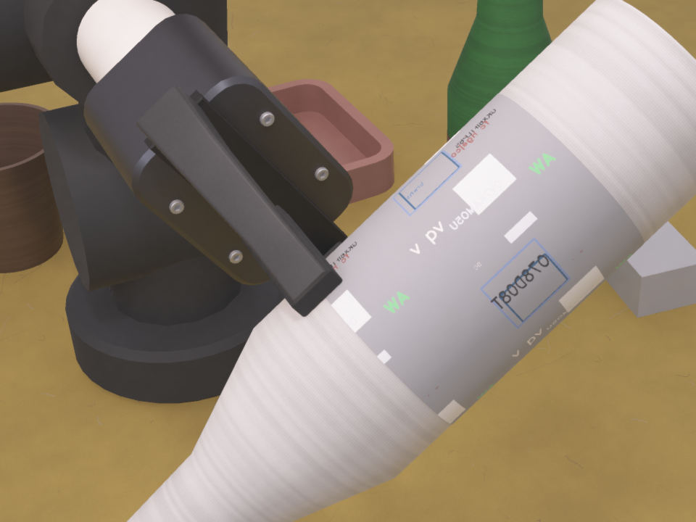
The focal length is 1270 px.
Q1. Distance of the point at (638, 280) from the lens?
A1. 0.69m

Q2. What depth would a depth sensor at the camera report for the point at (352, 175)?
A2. 0.8m

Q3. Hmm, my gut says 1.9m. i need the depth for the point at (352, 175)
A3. 0.8m

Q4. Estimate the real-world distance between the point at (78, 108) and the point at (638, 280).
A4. 0.31m

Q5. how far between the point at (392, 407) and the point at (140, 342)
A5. 0.33m

